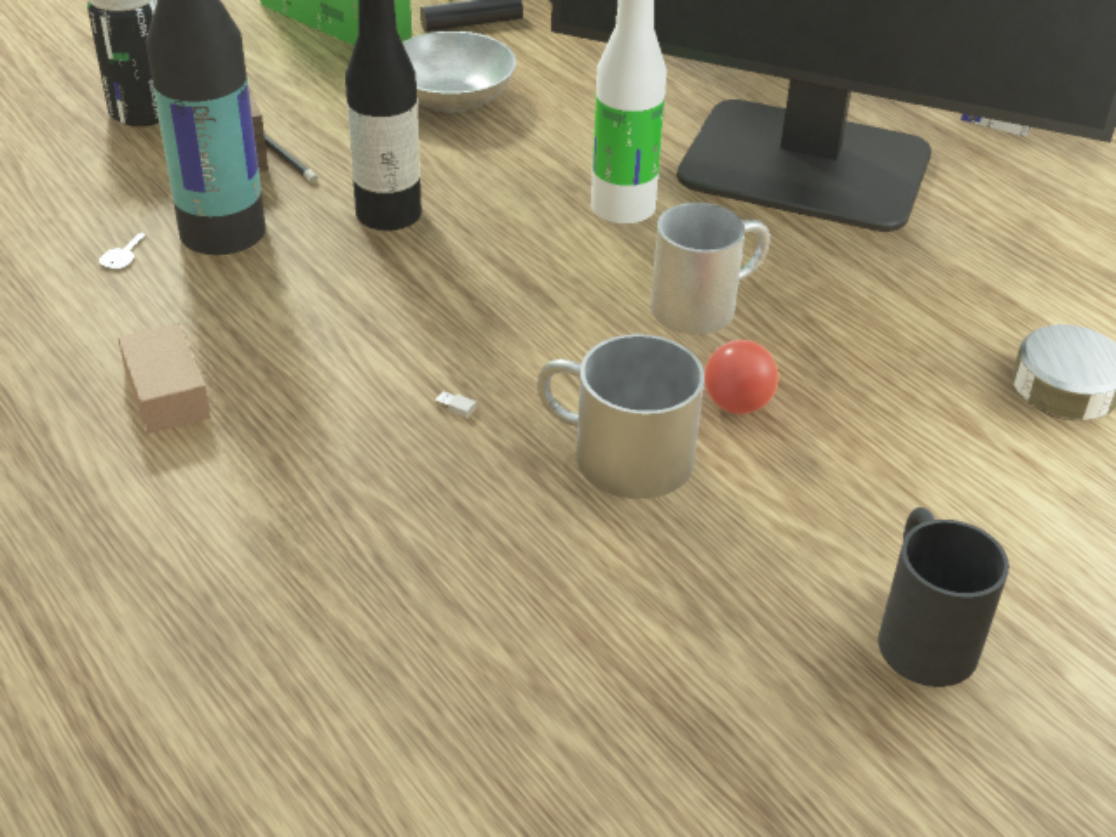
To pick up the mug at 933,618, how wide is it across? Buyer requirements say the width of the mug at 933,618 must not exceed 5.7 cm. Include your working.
Distance from the camera ≈ 91.8 cm
Edges: (892, 586), (991, 619)
Size in the image = √((991 − 892)² + (619 − 586)²) = 104 px
Focal length ≈ 1470 px
True size = distance from the camera × size in the image ÷ focal length = 91.8 × 104 ÷ 1470 = 6.5 cm
